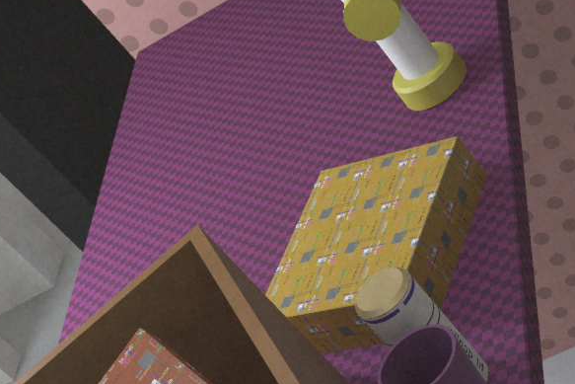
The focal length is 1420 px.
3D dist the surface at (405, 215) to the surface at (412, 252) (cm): 6
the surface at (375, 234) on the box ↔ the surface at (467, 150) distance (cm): 13
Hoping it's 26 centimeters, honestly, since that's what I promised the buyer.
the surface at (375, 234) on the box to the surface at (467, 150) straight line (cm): 13
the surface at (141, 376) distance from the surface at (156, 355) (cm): 2
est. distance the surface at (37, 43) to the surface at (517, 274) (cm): 154
